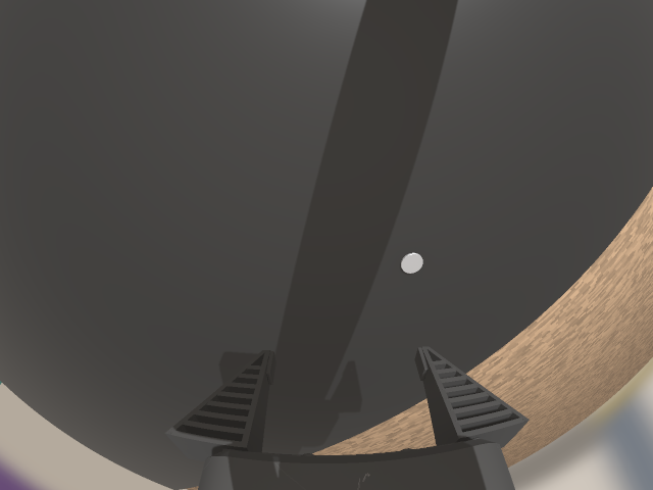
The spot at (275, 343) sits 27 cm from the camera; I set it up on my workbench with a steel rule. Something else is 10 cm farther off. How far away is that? 37 cm
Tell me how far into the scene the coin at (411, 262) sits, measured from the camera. about 22.7 cm
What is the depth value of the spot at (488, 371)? about 136.1 cm
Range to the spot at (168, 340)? about 27.1 cm
